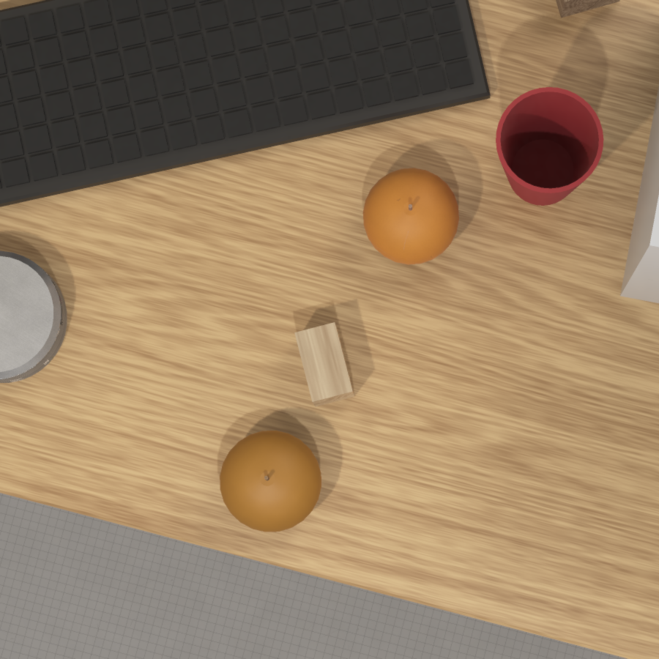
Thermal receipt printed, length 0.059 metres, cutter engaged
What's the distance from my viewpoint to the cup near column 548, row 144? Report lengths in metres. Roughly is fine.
1.6 metres
